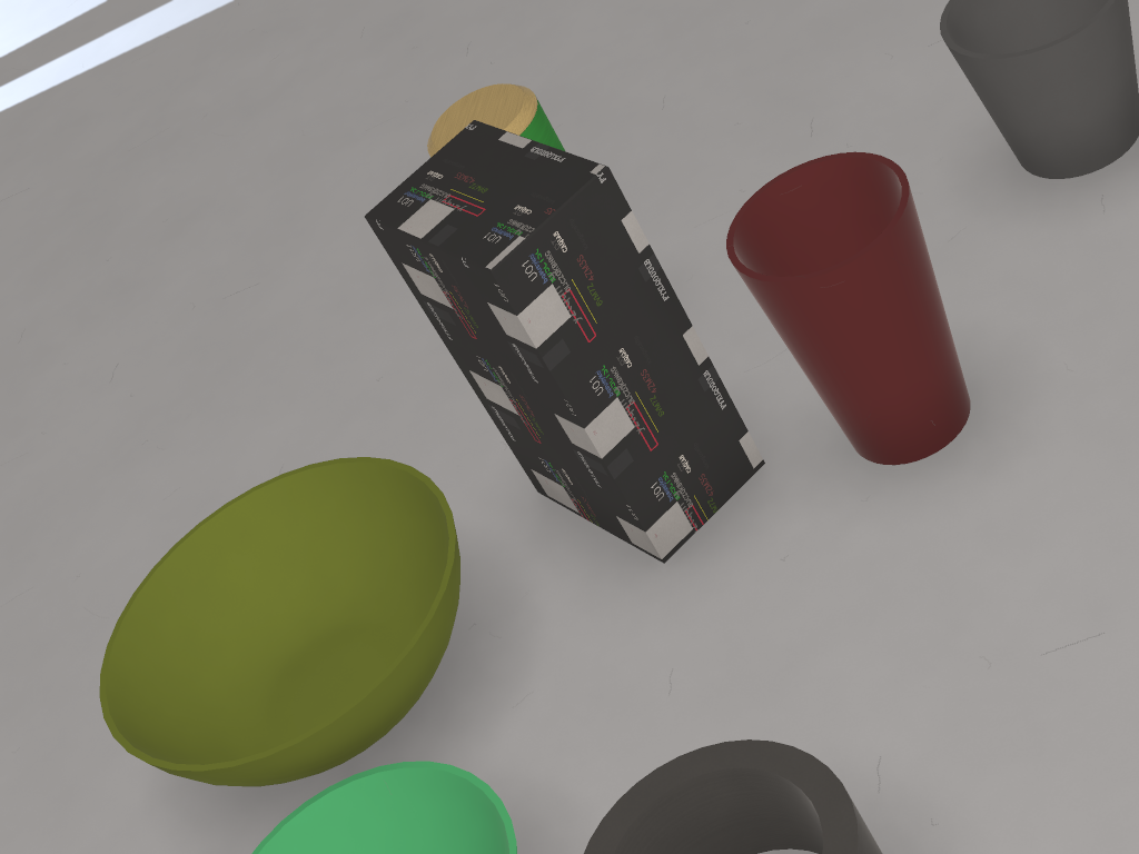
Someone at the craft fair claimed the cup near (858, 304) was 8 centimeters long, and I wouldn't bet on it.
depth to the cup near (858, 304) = 80 centimeters
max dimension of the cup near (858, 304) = 13 centimeters
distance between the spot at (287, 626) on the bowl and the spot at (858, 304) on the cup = 30 centimeters
